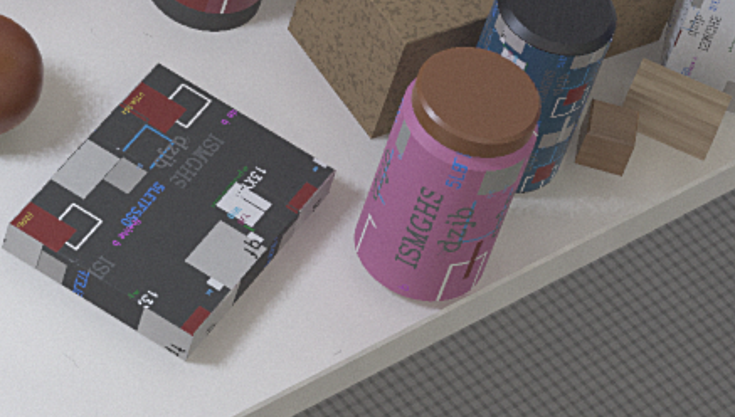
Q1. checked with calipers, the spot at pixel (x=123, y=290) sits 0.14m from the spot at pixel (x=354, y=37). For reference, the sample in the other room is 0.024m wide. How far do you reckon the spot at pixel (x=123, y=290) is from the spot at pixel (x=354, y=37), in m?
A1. 0.14

